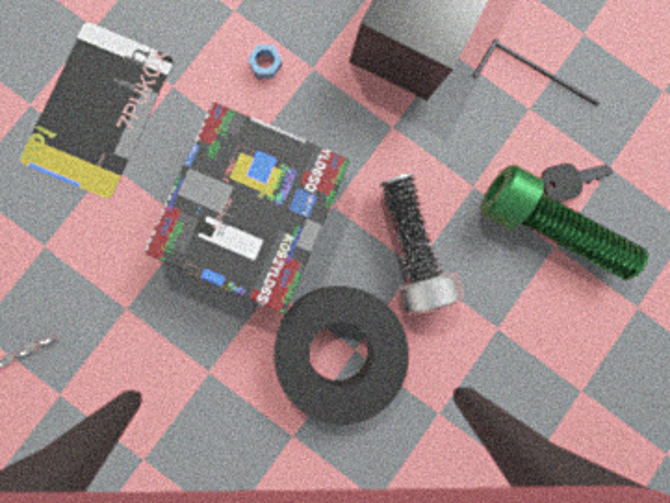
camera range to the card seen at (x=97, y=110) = 26.9 cm
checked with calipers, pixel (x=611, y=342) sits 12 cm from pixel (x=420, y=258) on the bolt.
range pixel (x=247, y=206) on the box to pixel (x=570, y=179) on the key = 17.8 cm
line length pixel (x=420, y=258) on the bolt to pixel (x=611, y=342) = 12 cm
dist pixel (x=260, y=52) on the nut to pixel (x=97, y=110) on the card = 9.4 cm
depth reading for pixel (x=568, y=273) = 29.1 cm
